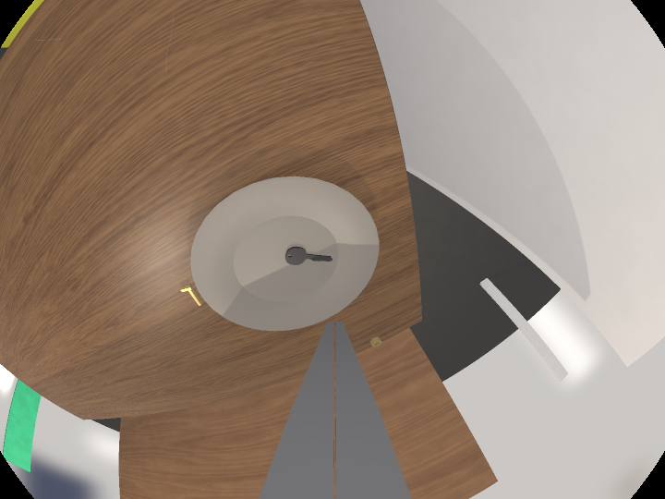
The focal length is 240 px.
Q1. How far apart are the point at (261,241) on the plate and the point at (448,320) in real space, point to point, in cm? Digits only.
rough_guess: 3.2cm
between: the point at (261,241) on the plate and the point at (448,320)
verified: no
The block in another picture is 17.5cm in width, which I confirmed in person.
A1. 222.9

